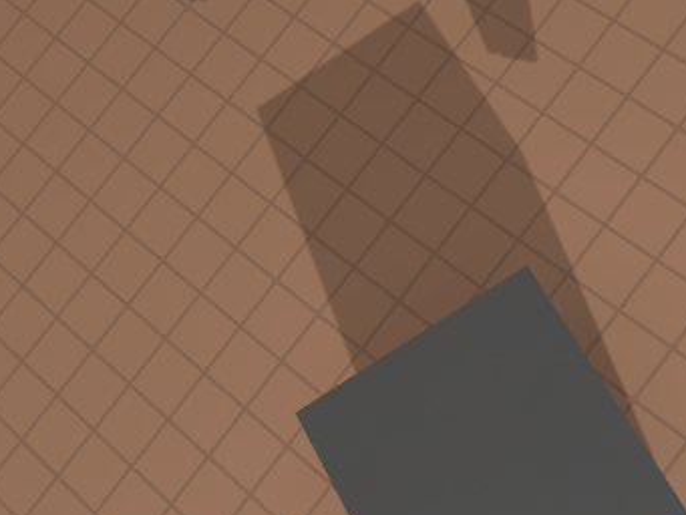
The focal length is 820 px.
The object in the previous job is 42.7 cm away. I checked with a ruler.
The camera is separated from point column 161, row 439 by 23.1 cm.
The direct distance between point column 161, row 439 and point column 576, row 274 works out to 12 cm.
